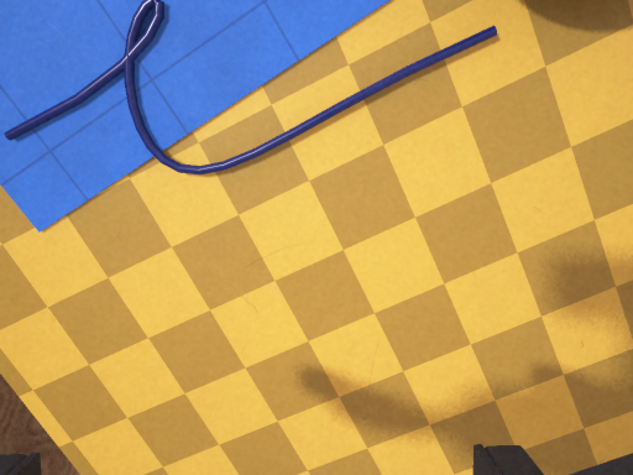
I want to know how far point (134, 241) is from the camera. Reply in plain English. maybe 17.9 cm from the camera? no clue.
It's 21.6 cm away.

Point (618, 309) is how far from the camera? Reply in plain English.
Approximately 22 cm.

